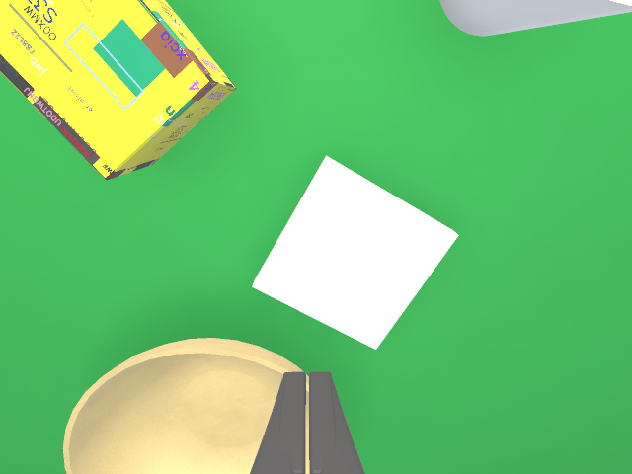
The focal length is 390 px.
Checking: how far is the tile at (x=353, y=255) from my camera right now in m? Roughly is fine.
0.21 meters

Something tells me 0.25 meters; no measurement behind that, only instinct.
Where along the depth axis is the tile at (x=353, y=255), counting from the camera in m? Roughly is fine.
0.21 meters

